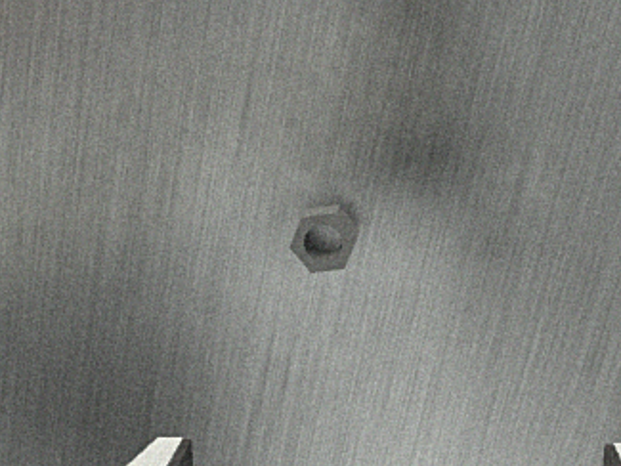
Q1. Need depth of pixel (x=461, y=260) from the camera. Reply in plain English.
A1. In camera coordinates, pixel (x=461, y=260) has a depth of 15.8 cm.

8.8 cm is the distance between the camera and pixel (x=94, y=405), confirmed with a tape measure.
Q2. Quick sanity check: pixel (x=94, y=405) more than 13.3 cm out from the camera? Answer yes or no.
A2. no

